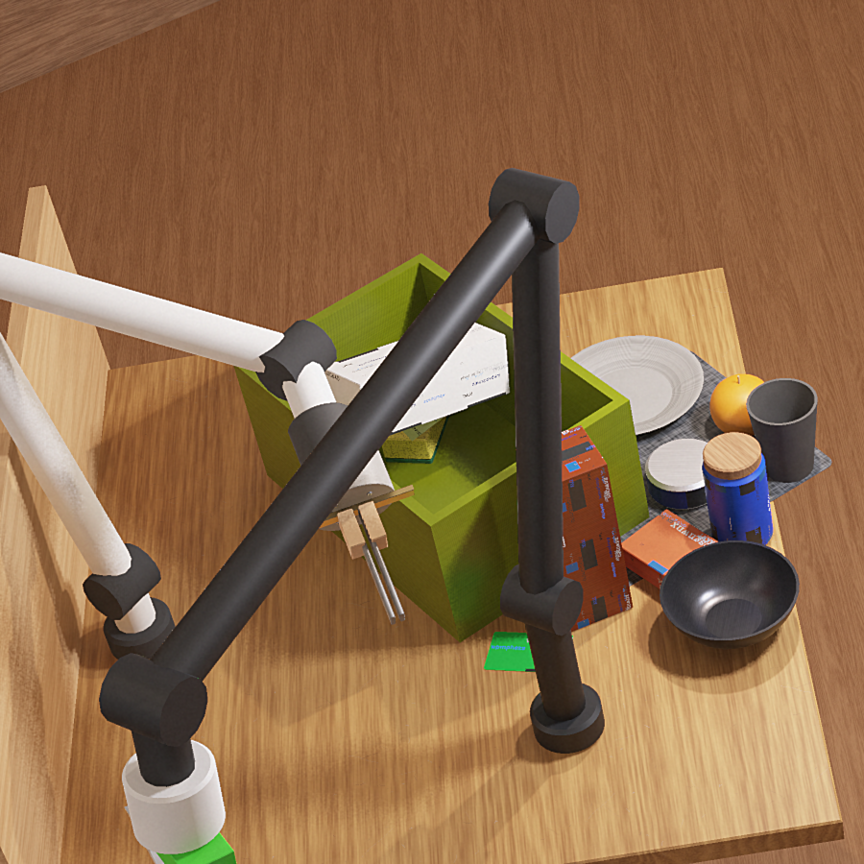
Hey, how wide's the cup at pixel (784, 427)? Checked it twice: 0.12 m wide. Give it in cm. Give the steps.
Physical span: about 12.0 cm (your figure)
So the width is 12.0 cm.
